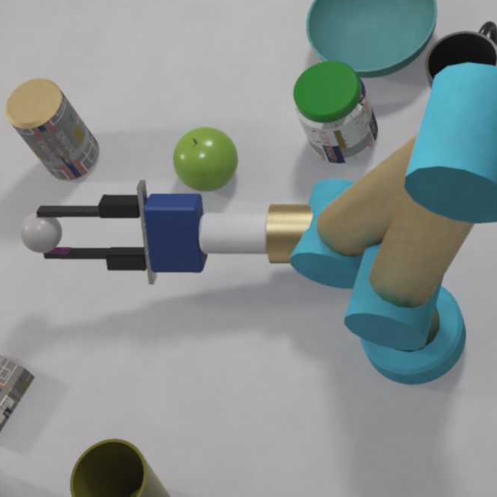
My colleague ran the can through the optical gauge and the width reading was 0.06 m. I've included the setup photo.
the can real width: 0.06 m.
